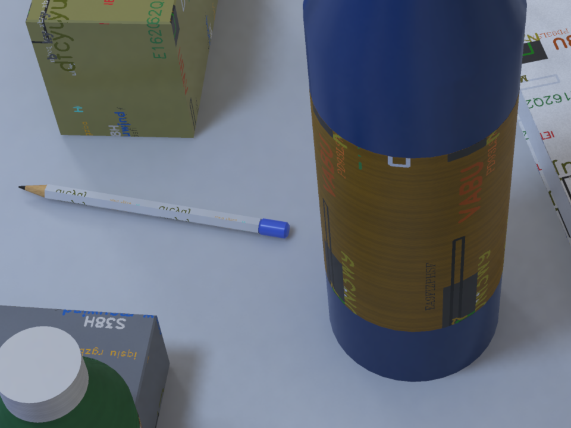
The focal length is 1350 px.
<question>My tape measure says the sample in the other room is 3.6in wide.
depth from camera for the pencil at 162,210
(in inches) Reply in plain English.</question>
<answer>The depth at the pencil at 162,210 is 25.2in.</answer>
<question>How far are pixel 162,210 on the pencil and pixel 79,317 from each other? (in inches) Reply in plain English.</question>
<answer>The 3D distance between pixel 162,210 on the pencil and pixel 79,317 comes to 3.6in.</answer>
